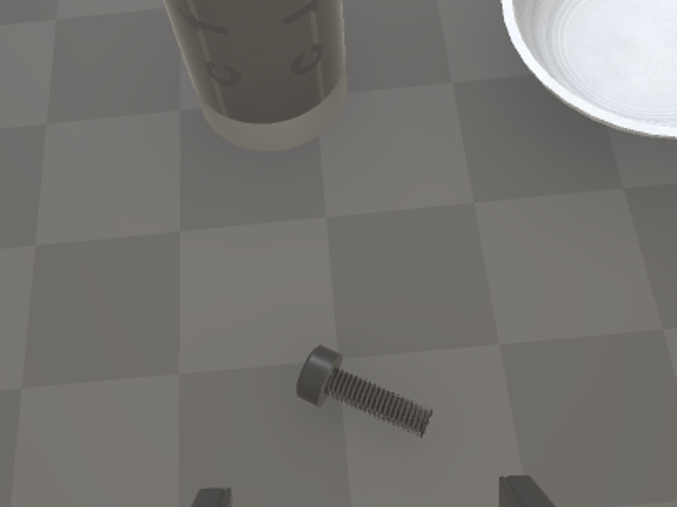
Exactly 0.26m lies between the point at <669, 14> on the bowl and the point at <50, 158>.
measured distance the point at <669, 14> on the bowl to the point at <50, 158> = 0.26m.
